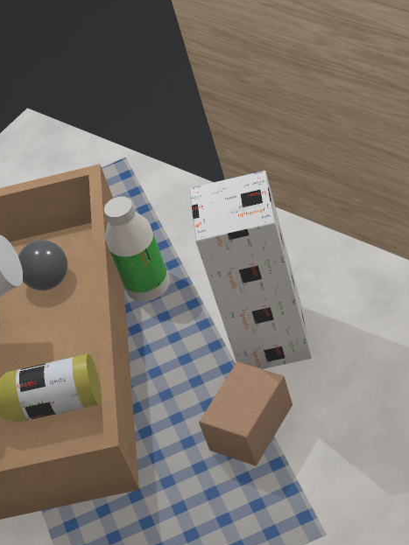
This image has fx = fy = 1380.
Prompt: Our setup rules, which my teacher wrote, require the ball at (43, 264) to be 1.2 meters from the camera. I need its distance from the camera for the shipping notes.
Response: 1.51 meters

